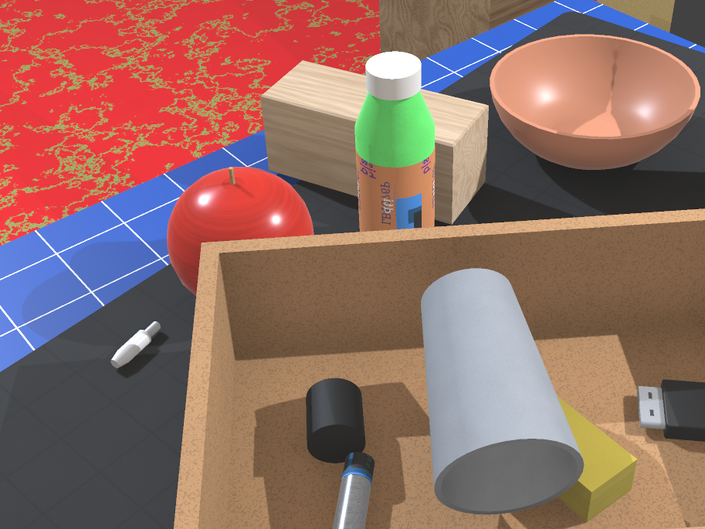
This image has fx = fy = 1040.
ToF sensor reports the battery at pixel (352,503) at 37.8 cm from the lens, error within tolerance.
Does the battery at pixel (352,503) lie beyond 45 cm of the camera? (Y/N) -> N
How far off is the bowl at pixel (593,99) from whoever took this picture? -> Approximately 59.5 cm
